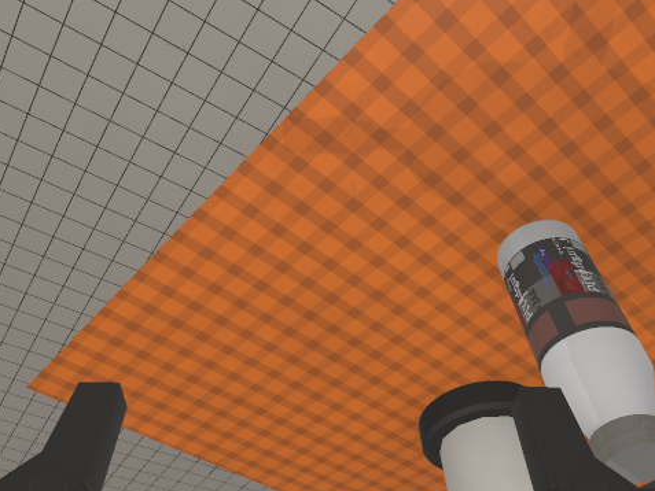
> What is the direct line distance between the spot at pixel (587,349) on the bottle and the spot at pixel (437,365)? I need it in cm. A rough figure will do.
Around 15 cm
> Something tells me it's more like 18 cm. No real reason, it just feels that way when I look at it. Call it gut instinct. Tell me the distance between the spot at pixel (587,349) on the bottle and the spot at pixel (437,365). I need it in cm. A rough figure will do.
Around 15 cm
